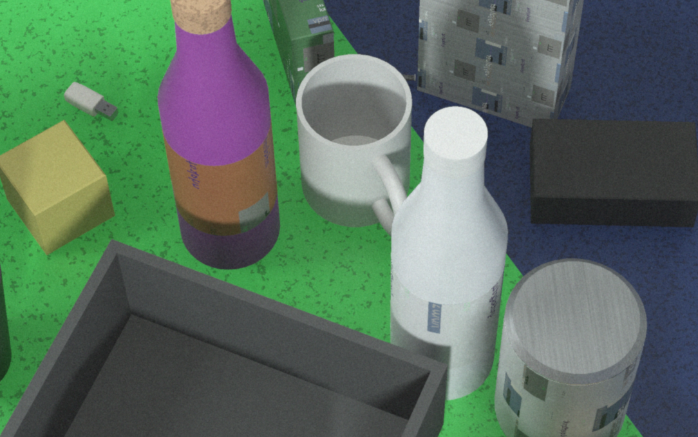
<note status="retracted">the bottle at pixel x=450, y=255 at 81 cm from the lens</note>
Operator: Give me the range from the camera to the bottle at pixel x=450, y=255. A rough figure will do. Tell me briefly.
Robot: Approximately 96 cm.
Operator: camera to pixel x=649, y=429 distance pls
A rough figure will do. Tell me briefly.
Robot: About 108 cm from the camera.
